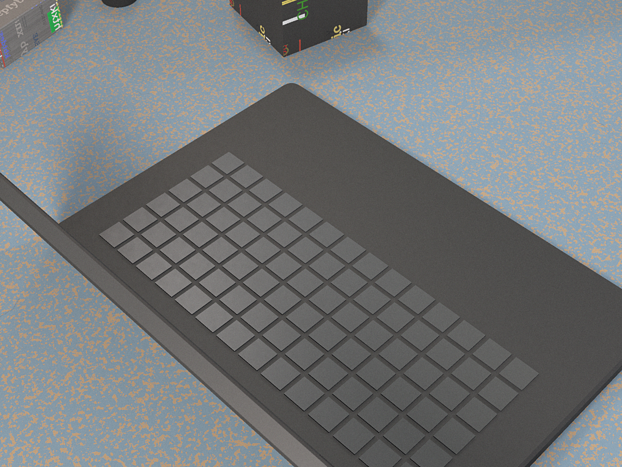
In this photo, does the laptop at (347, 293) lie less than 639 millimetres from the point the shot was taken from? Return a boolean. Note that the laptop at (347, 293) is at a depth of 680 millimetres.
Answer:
false
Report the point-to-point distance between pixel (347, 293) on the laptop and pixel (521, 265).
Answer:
128 millimetres
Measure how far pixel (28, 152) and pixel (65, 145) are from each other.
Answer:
30 millimetres
